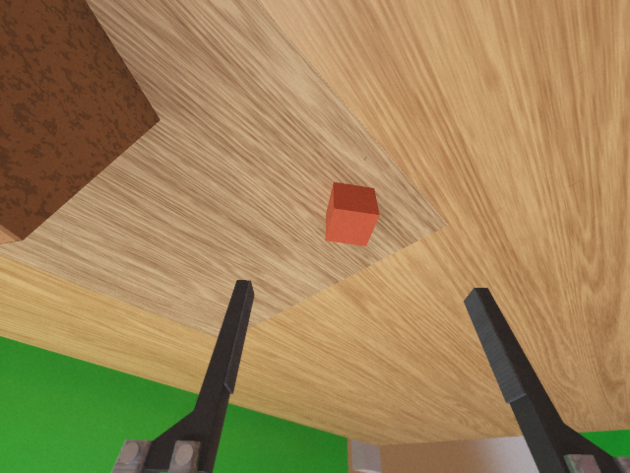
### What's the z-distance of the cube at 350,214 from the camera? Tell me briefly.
Estimated at 14.7 centimeters.

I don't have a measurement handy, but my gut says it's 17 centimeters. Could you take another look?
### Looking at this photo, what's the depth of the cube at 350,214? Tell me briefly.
Around 14.7 centimeters.

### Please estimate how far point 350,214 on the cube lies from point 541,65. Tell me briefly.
Somewhere around 10.6 centimeters.

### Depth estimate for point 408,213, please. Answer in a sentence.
That's 17.7 centimeters.

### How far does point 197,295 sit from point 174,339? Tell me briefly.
12.4 centimeters

